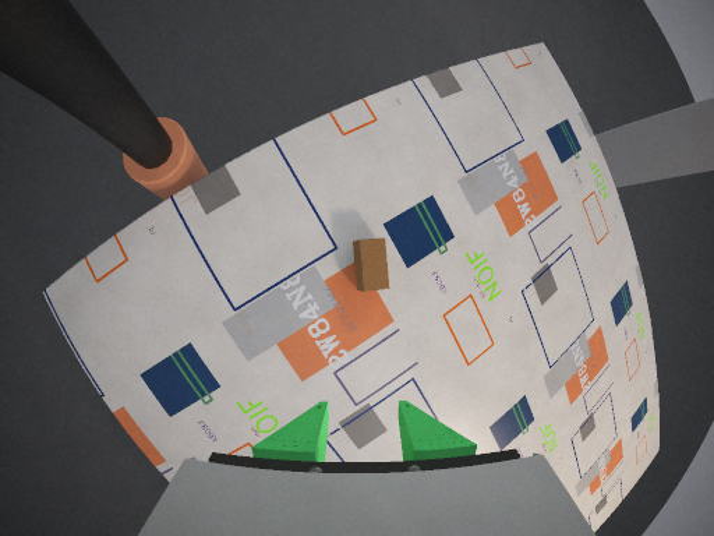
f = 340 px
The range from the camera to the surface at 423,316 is 474mm.
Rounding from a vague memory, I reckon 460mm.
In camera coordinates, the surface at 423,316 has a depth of 474mm.
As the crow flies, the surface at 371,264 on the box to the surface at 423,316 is 117mm.
